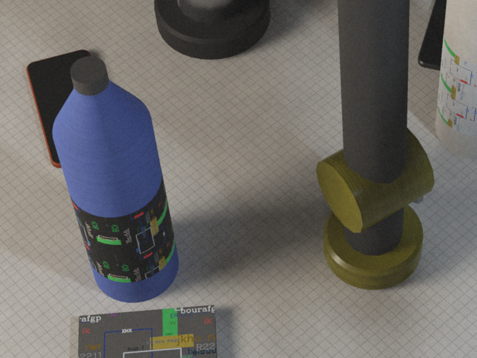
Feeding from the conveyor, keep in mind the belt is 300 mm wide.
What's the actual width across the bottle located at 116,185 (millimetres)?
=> 85mm
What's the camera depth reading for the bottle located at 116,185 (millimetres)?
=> 1160mm
